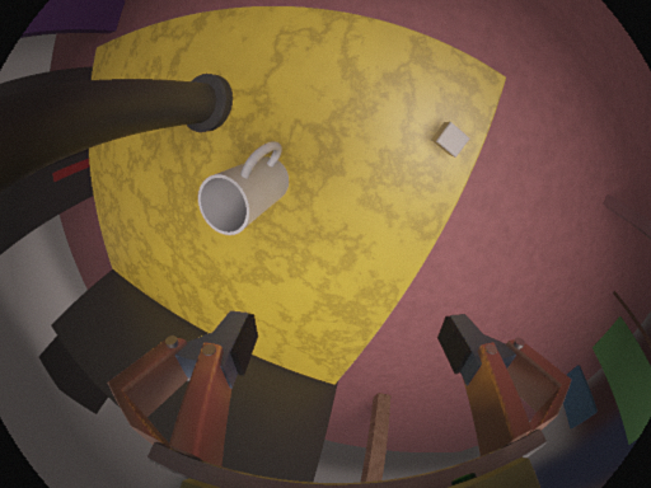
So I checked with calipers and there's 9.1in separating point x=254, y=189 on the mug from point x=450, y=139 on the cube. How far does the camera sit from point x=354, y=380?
The depth is 72.4in.
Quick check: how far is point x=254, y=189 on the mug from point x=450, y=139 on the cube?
Based on your figure, 9.1in.
